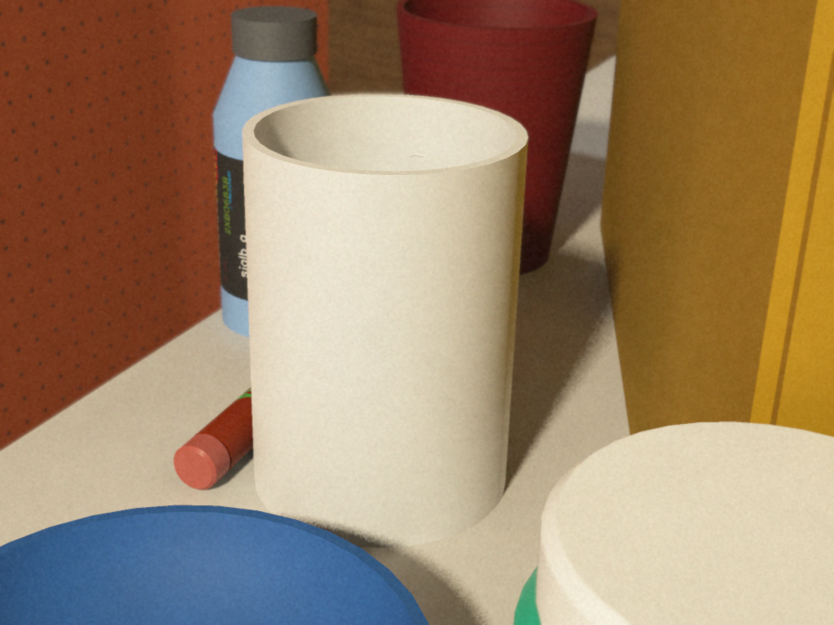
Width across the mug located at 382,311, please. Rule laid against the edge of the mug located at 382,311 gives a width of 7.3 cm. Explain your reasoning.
Actual size ≈ 7.3 cm (as stated)
Answer: 7.3 cm
